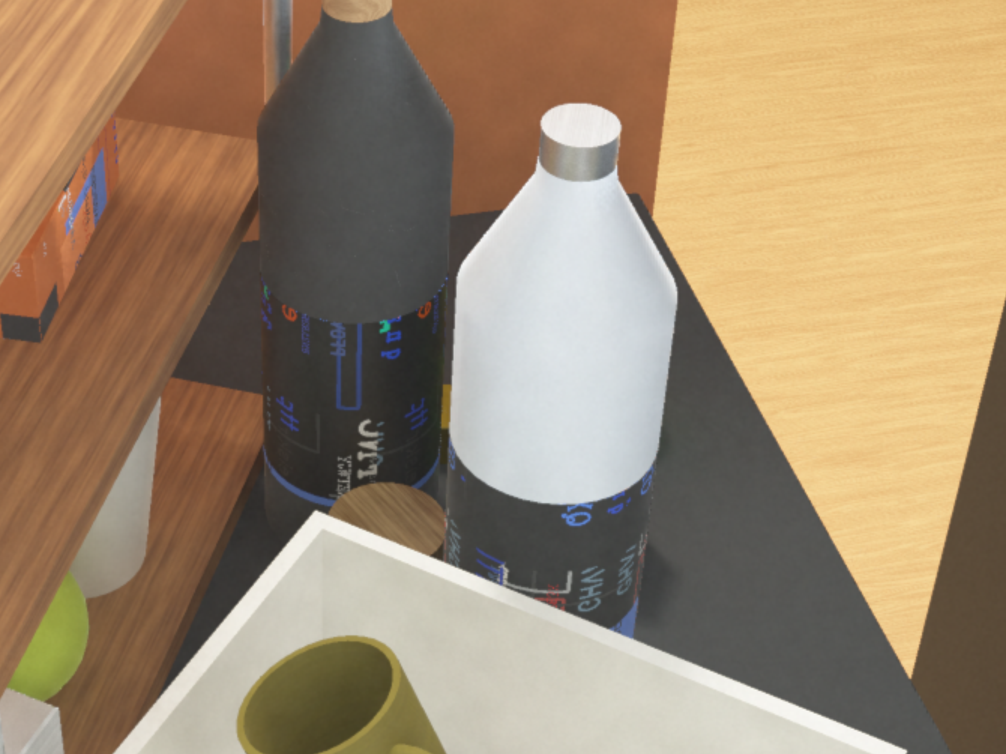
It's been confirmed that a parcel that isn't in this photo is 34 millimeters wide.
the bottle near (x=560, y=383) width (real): 85 millimeters
